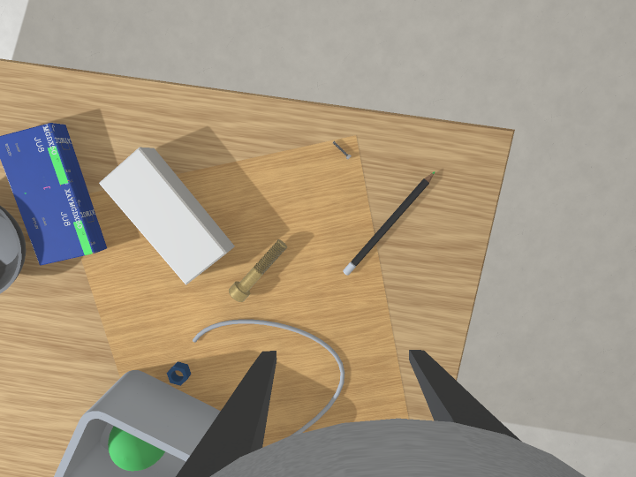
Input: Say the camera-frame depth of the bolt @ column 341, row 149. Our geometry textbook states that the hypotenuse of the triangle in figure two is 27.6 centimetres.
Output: It's about 35.4 centimetres away.
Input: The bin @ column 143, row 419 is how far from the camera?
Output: Its depth is about 36 centimetres.
